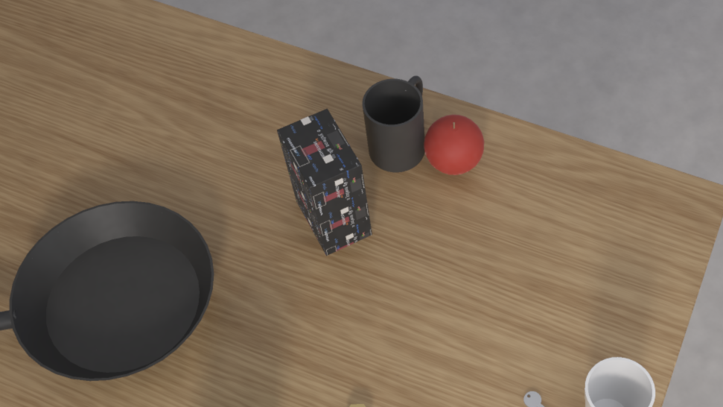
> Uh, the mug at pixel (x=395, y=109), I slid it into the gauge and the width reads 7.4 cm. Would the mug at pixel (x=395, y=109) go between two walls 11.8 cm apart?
yep
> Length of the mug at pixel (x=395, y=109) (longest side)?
roughly 12.1 cm
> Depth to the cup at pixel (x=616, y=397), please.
roughly 107.9 cm
